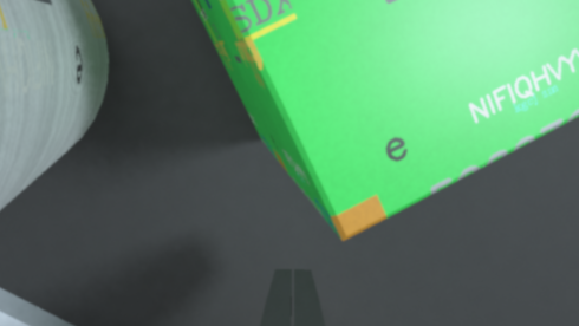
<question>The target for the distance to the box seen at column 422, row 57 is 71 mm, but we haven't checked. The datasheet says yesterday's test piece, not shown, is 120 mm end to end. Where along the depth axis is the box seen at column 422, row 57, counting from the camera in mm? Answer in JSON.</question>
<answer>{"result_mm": 79}</answer>
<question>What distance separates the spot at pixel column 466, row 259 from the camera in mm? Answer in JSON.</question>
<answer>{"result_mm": 194}</answer>
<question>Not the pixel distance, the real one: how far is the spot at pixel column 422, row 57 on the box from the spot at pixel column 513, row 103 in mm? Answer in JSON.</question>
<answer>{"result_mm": 16}</answer>
